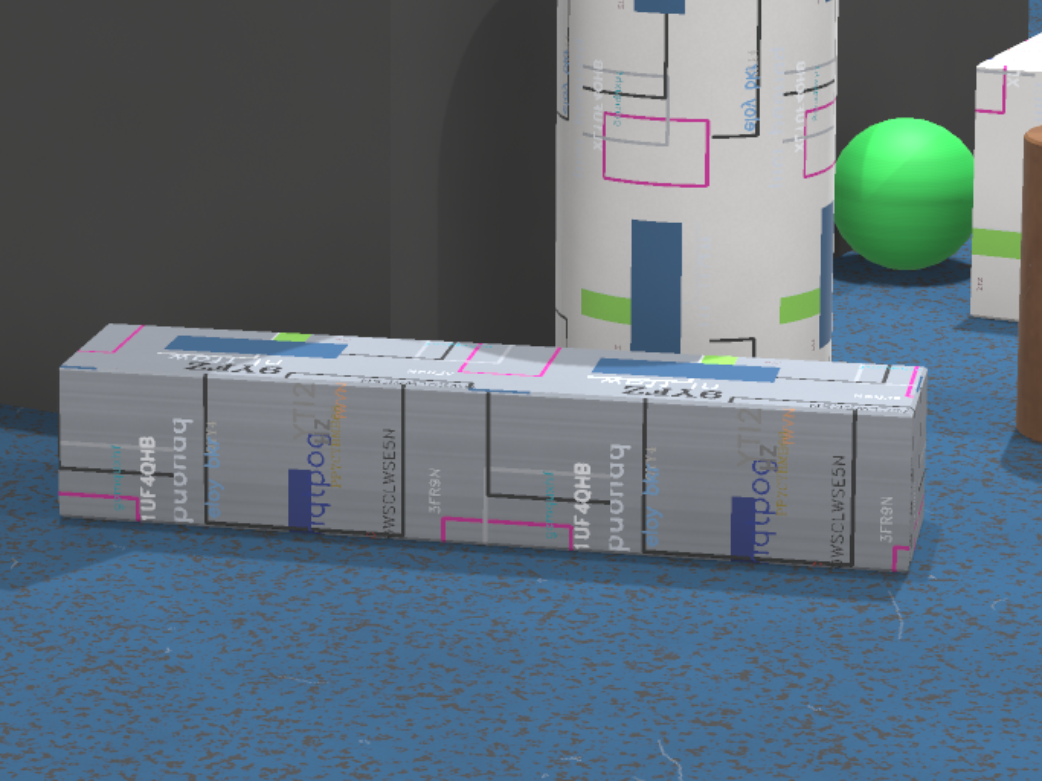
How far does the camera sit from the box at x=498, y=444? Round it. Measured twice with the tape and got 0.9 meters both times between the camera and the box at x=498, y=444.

0.9 meters from the camera.

